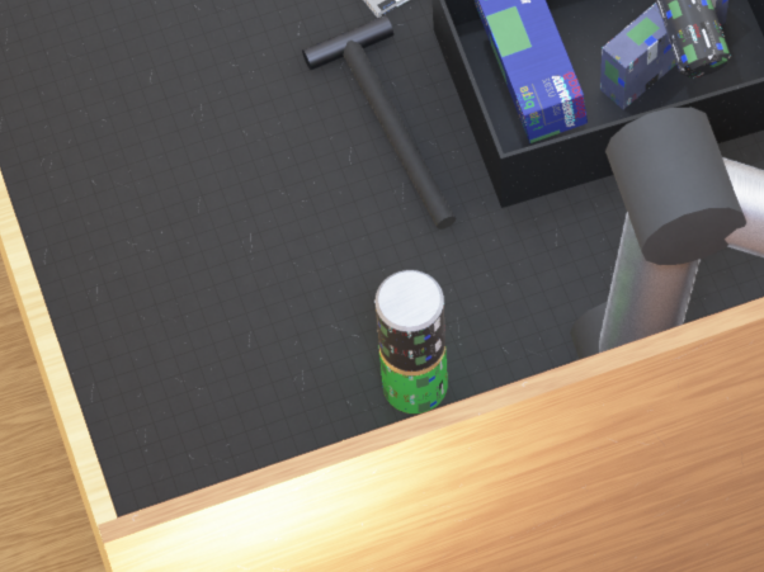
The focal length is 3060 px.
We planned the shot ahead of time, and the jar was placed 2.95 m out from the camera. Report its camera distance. 2.95 m
